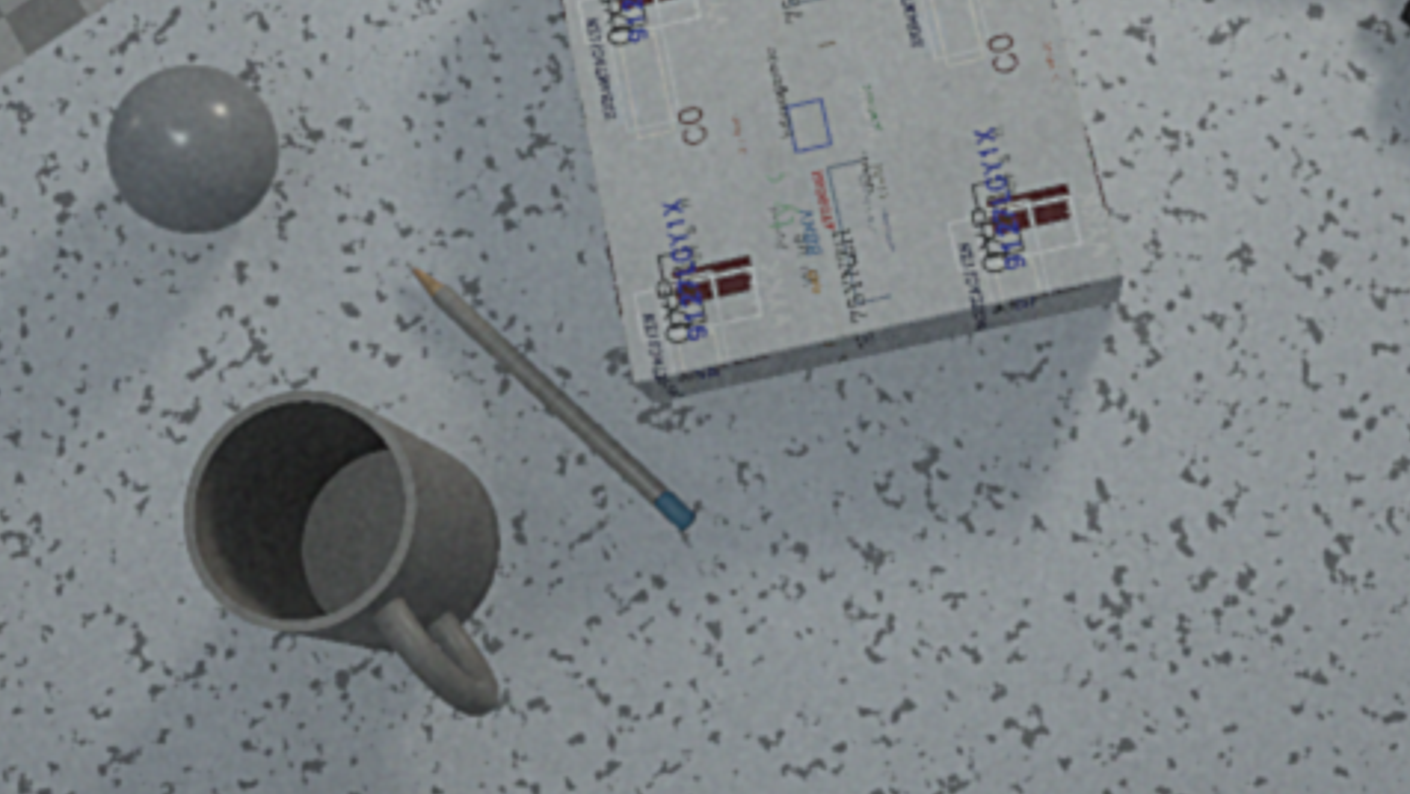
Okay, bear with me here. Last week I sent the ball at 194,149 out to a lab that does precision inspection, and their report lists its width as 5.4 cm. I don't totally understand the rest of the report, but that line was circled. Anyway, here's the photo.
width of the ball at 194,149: 5.4 cm.
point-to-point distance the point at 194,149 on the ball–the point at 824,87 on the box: 20.3 cm.
